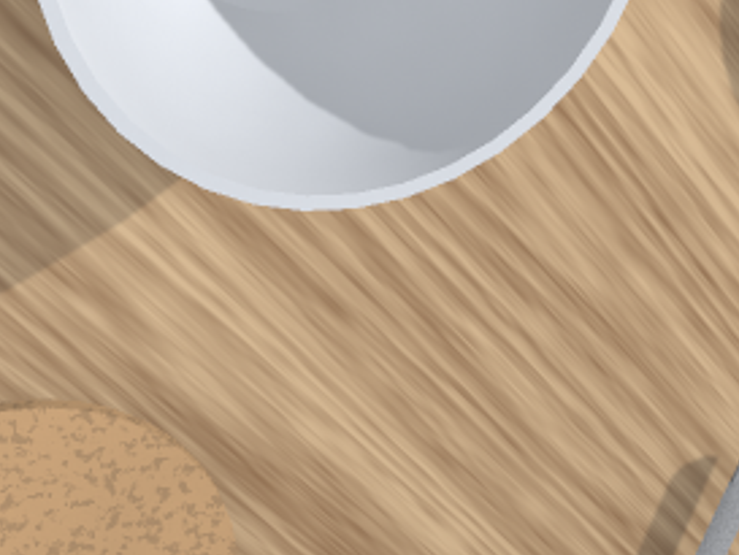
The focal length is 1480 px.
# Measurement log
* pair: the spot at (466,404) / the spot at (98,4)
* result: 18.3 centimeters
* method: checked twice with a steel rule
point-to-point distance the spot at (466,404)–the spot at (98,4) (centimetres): 18.3
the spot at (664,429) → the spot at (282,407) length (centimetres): 13.1
